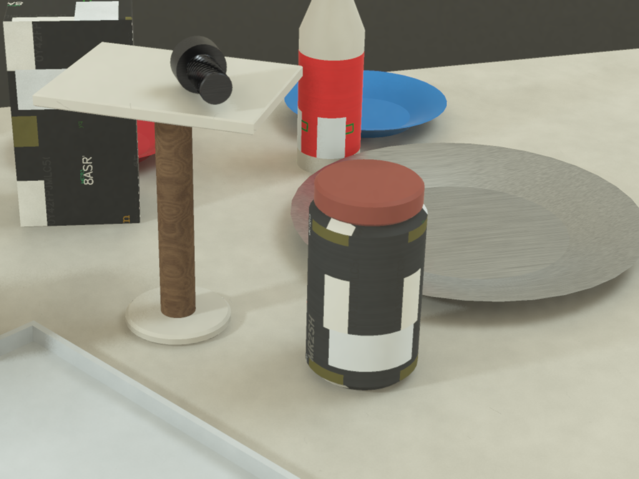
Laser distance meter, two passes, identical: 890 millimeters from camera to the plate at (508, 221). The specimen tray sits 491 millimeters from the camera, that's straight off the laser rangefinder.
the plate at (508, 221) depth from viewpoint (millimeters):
890
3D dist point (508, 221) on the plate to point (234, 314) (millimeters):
211
